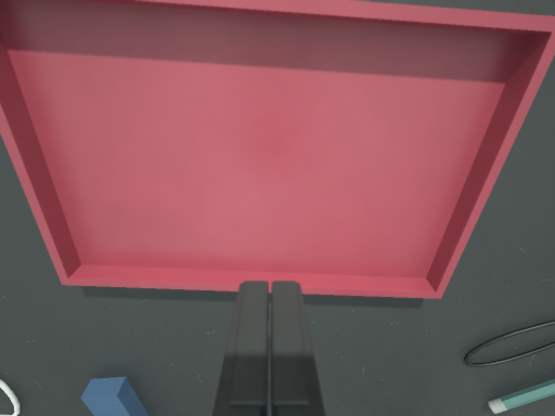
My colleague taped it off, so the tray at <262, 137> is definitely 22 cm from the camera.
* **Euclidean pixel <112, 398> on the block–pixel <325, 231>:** 34.9 cm.
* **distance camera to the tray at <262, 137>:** 22 cm.
